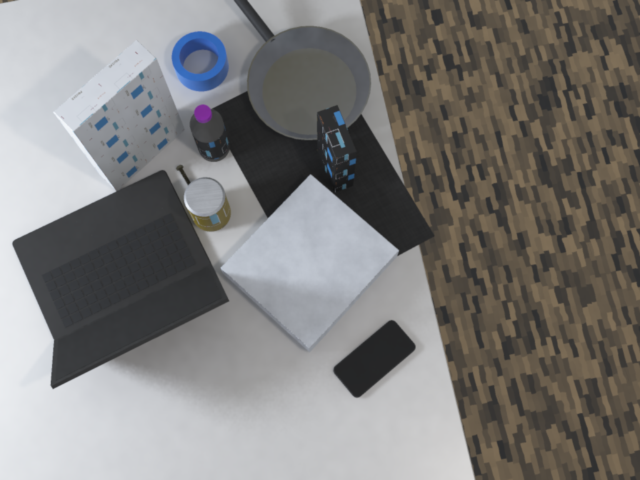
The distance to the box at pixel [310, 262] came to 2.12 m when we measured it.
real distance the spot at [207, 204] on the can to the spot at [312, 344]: 0.41 m
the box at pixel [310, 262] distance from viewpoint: 2.12 m
